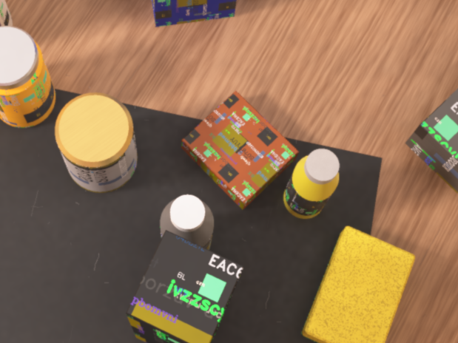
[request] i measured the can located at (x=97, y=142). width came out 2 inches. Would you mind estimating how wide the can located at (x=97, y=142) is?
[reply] 2 inches
